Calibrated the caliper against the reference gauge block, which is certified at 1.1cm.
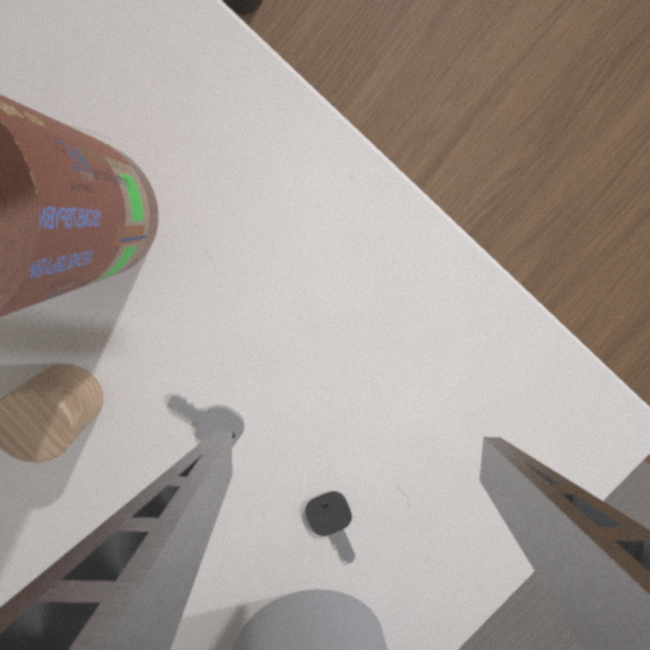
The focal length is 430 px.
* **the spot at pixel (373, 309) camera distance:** 21.1cm
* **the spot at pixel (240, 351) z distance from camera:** 20.8cm
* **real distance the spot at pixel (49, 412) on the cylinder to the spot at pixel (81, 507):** 7.6cm
